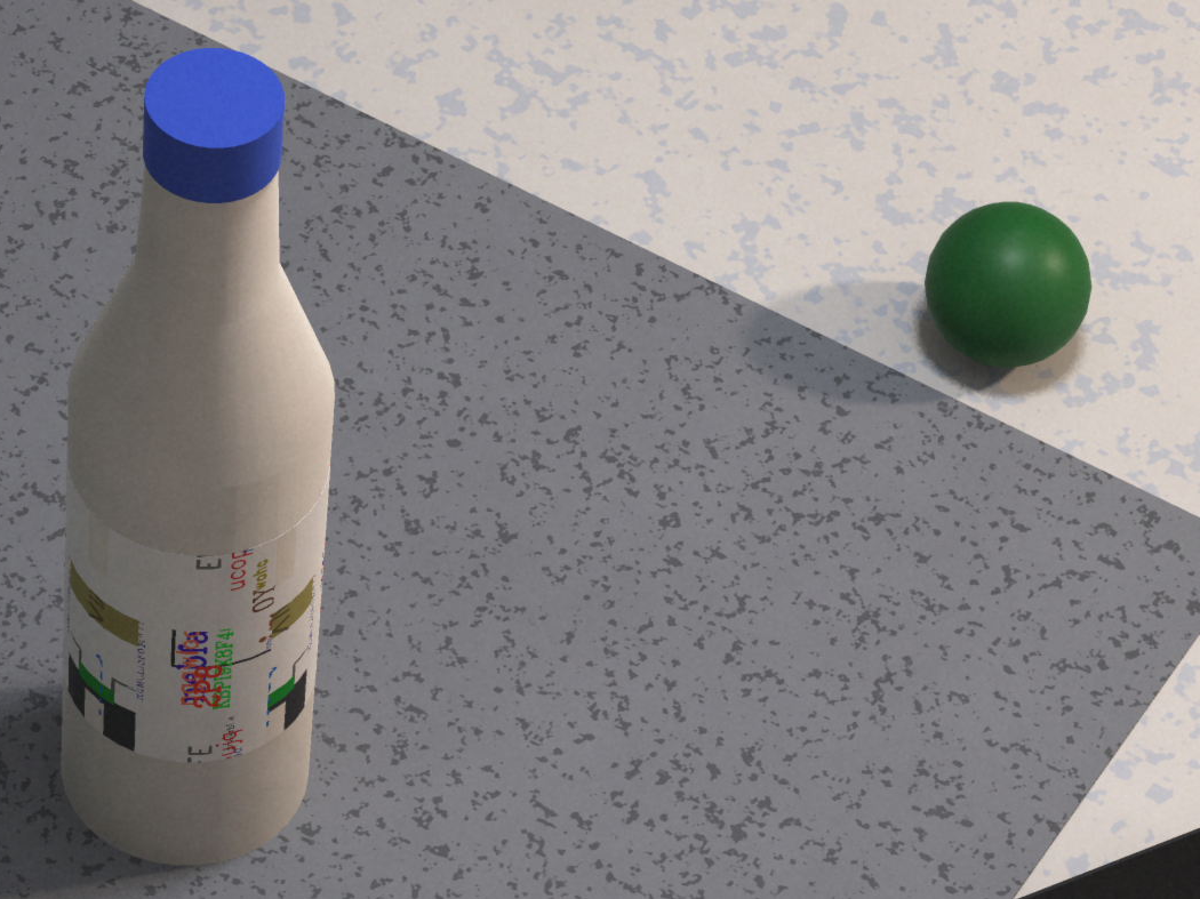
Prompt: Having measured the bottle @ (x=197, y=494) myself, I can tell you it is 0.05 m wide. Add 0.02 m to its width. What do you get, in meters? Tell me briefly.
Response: That would be 0.07 m.

